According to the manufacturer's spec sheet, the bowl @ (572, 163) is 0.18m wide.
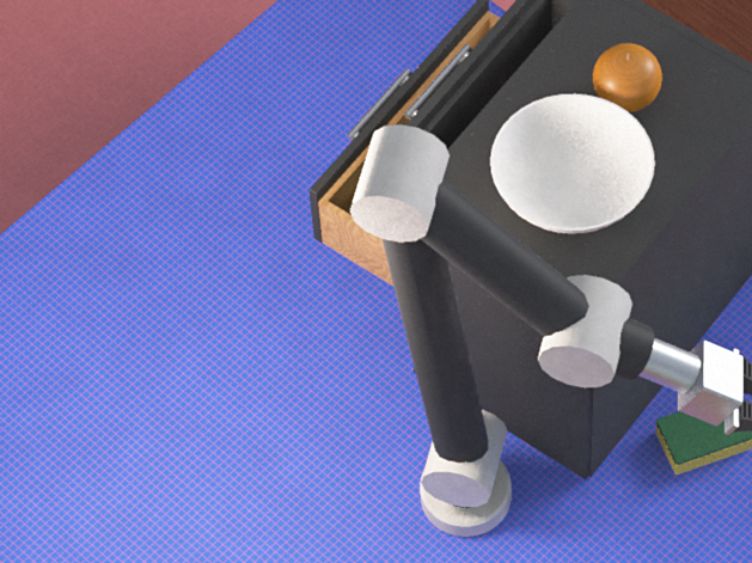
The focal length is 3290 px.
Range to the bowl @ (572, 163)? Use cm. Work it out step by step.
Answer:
Physical size ~ 18.0 cm (as stated)
Edge pixels: (491, 163), (653, 163)
Apparent size = 653 - 491 = 162 px
Depth = focal length * physical size / apparent size = 3290 * 18.0 / 162 = 365.6 cm
